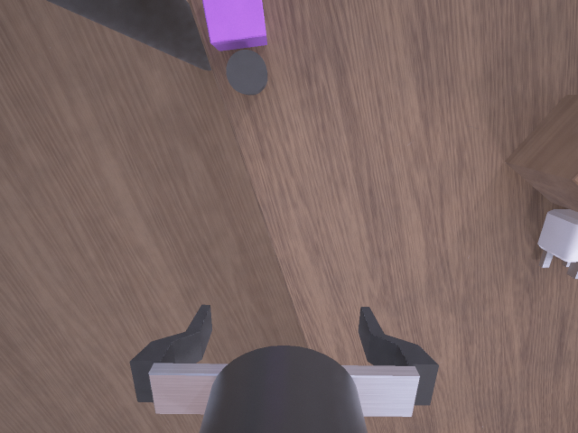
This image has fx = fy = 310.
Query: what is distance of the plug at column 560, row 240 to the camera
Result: 248 millimeters
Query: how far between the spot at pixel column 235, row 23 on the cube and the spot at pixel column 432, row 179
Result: 181 millimeters
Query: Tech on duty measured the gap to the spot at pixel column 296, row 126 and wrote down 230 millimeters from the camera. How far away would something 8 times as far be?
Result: 1840 millimeters
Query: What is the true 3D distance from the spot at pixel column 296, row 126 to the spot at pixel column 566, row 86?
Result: 203 millimeters
